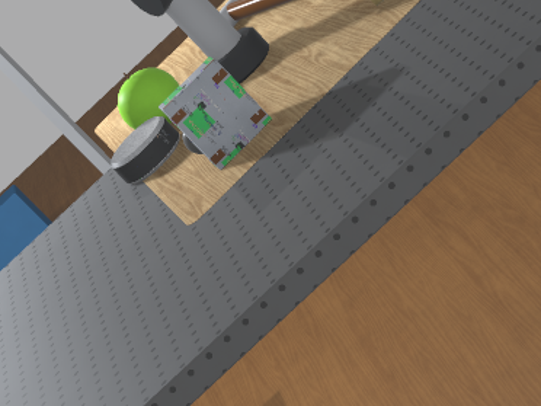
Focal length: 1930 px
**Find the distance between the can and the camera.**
~2.23 meters

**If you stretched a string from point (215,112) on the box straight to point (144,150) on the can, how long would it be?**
~0.2 meters

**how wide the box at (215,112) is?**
~0.1 meters

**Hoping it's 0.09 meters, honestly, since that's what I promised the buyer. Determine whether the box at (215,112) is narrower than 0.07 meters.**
no

